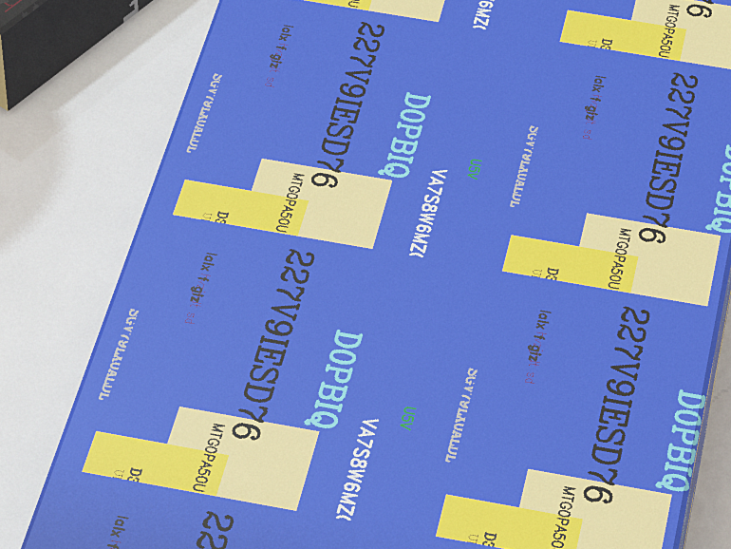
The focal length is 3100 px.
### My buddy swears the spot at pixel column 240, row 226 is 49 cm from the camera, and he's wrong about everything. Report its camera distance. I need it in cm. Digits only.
49.5

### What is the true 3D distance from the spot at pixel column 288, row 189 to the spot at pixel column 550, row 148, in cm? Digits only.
4.4

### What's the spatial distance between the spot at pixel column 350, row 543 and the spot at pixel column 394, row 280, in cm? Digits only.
5.2

